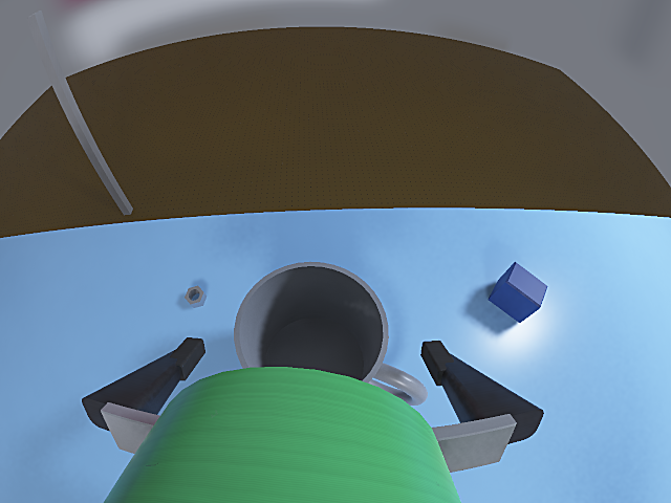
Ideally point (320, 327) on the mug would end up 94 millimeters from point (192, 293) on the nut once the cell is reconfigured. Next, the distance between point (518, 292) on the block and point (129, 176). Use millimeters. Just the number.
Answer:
2097
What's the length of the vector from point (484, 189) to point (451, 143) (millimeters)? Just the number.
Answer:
453
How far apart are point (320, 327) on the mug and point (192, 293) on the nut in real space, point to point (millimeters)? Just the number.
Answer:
116
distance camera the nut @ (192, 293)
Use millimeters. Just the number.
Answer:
244
